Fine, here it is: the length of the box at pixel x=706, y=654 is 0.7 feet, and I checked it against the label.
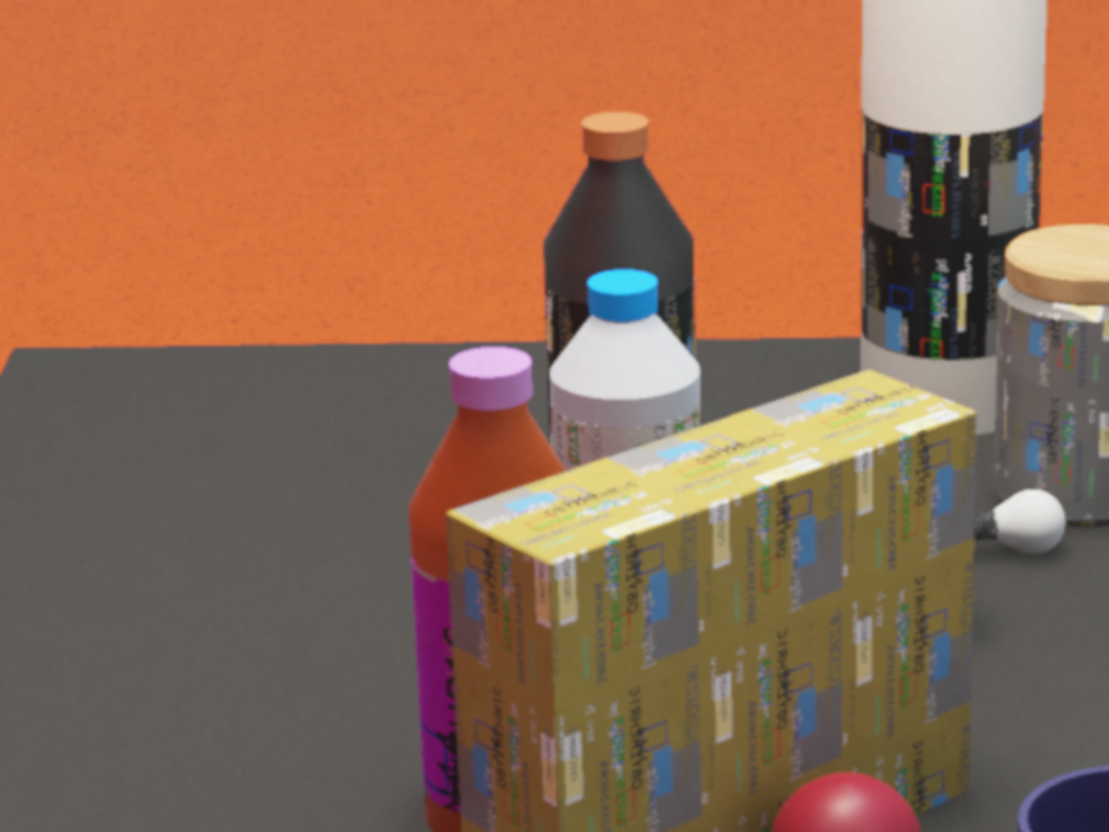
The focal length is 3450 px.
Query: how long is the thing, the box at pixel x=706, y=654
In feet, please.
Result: 0.7 feet
